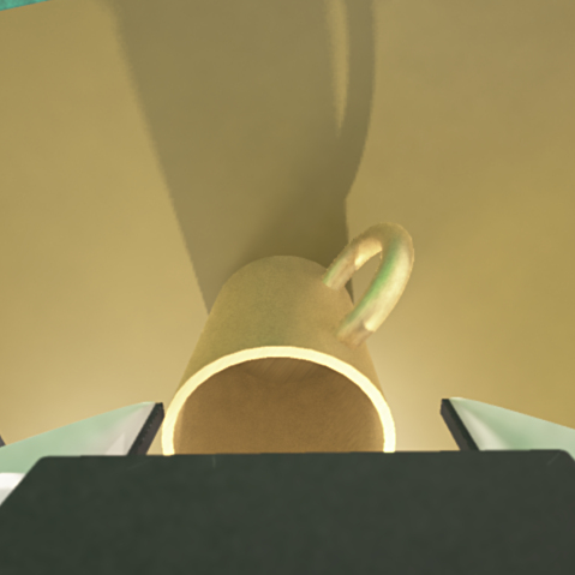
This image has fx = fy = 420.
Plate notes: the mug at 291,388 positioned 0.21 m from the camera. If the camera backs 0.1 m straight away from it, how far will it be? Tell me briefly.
Going by the figure you gave, it's 0.31 m.
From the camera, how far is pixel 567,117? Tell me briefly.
It's 0.17 m away.
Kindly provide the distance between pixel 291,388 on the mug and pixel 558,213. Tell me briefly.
Straight line: 0.15 m.
